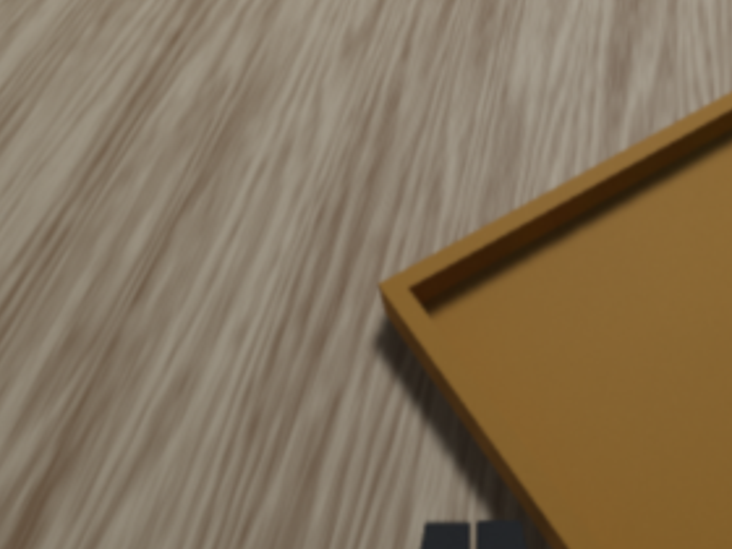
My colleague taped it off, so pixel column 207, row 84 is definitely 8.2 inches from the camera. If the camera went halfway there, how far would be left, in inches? 4.1
